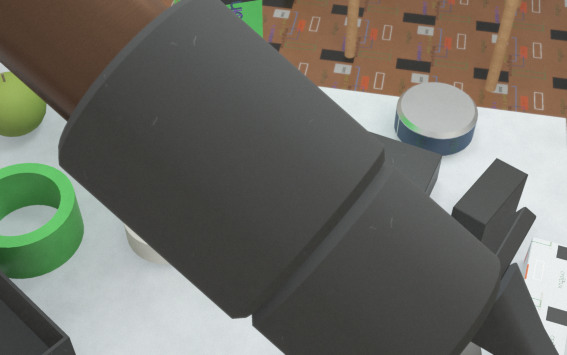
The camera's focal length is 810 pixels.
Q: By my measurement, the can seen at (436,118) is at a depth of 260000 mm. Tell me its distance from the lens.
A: That 260000 mm doesn't fit this picture. I'd estimate 840 mm.
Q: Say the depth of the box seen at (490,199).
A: 738 mm
